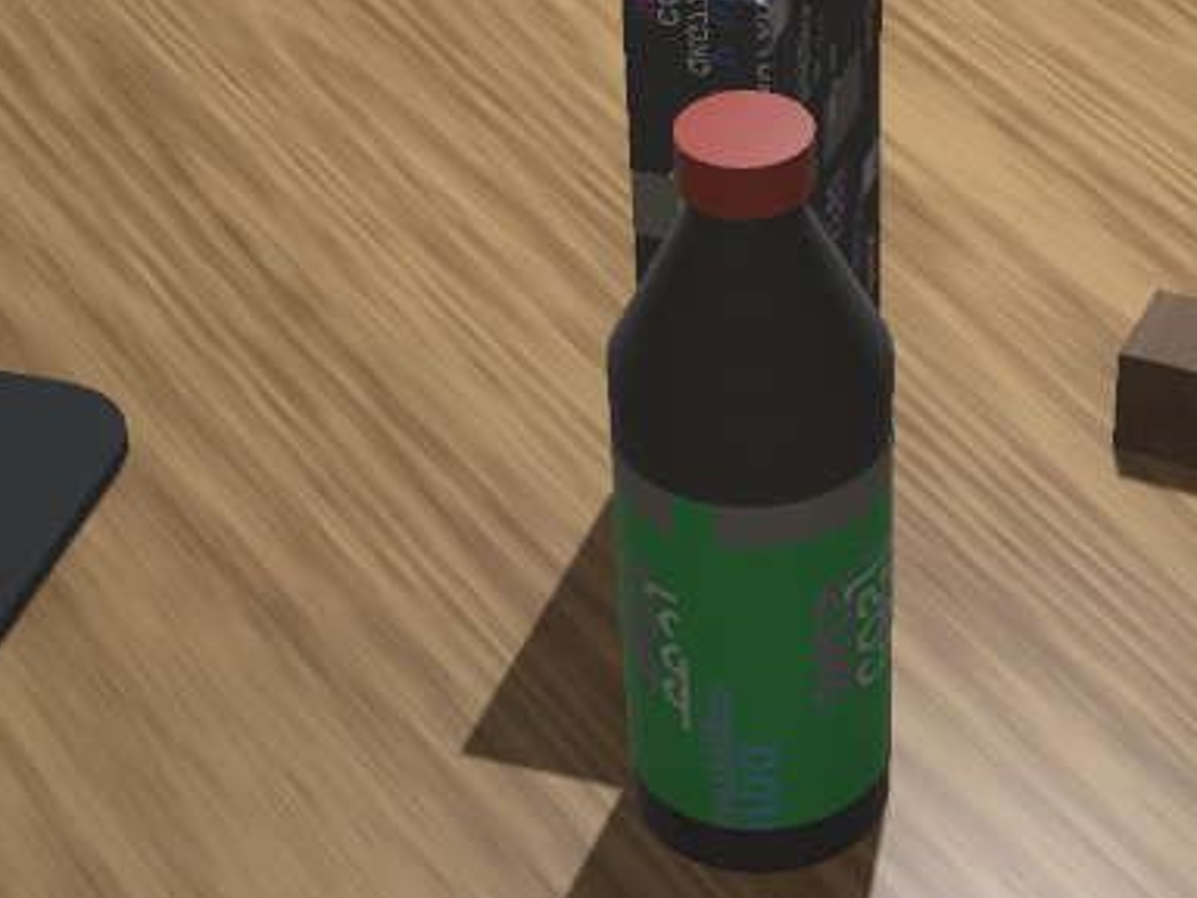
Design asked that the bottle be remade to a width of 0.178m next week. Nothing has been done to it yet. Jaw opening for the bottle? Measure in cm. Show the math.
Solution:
Distance: about 75.6 cm
Endpoints: (615, 481), (893, 481)
Size in pixels = 893 - 615 = 278 px
Focal length: about 3370 px
Real size = distance * size in pixels / focal length = 75.6 * 278 / 3370 = 6.2 cm
